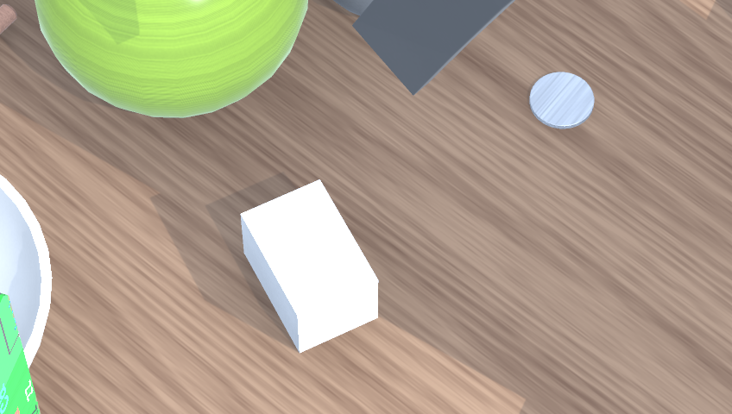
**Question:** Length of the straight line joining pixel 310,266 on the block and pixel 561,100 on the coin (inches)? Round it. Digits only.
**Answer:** 4

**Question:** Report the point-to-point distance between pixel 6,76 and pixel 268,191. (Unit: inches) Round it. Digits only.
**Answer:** 4

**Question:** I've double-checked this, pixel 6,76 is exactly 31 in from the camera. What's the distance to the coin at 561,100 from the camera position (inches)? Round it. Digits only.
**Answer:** 31

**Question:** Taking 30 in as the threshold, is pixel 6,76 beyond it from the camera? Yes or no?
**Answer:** yes

